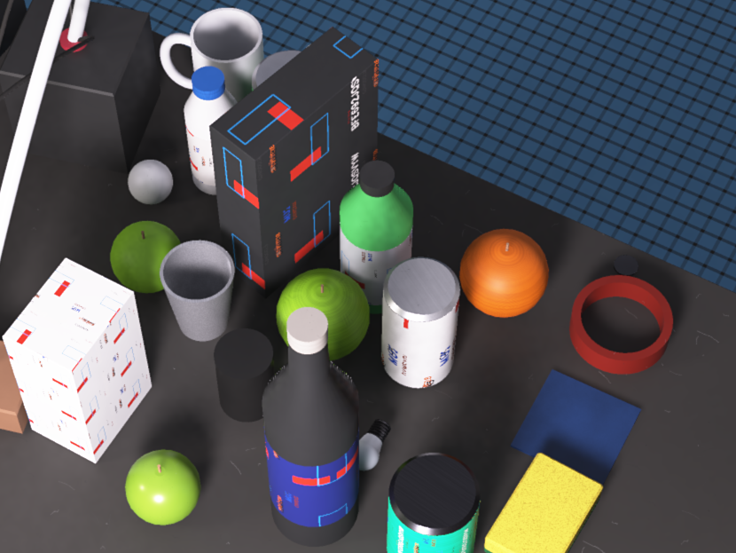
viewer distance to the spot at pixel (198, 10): 3.04 metres
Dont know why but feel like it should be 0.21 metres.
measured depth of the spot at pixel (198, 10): 3.04 metres
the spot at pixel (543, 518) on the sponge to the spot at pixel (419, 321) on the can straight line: 0.2 metres
